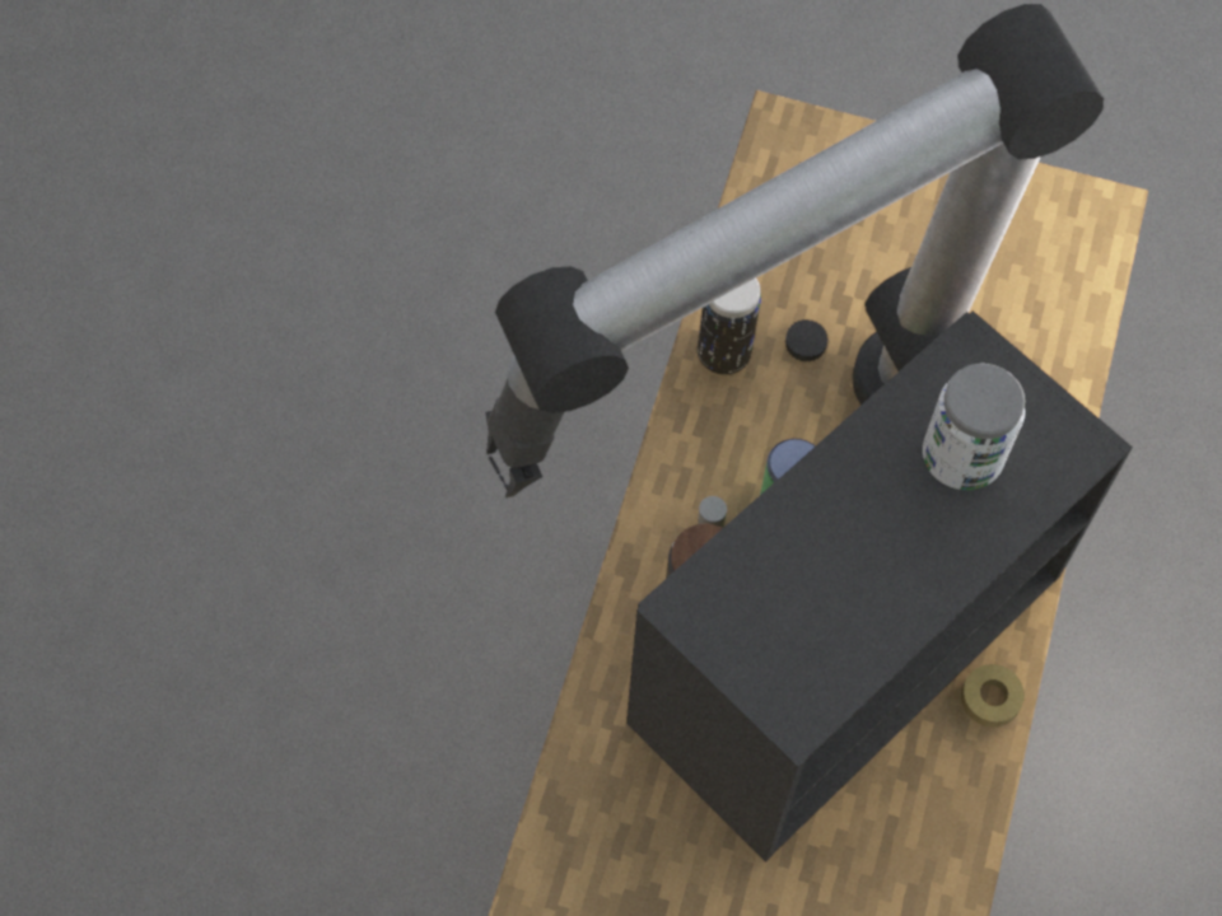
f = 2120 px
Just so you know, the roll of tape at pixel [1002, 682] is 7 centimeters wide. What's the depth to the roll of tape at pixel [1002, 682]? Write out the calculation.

Real size ≈ 7.0 cm (your figure)
Edges: (970, 717), (1014, 674)
Size in pixels = √((1014 - 970)² + (717 - 674)²) = 62 px
Distance from the camera = focal length · real size / size in pixels = 2120 · 7.0 / 62 = 239.4 cm
